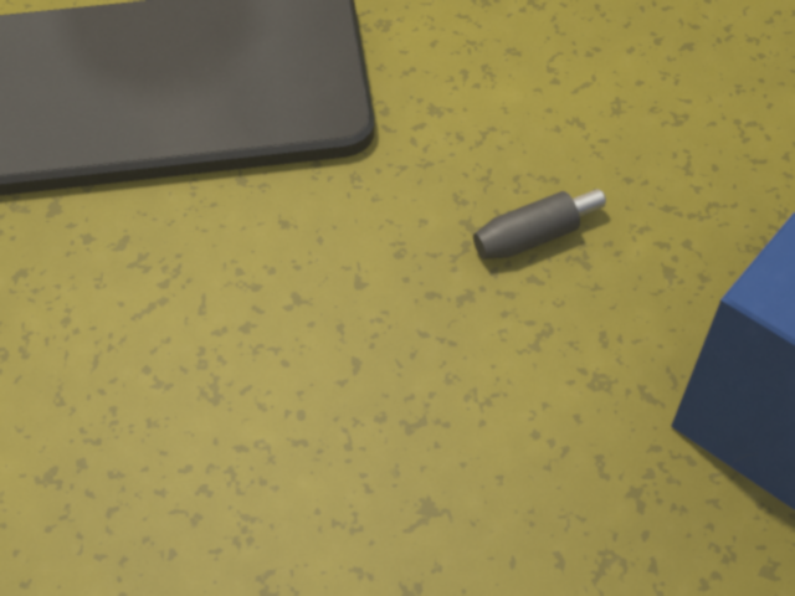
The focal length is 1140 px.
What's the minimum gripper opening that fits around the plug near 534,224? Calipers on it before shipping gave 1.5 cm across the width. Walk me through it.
Physical size = 1.5 cm (as stated)
There's nothing to calculate: the width is 1.5 cm.
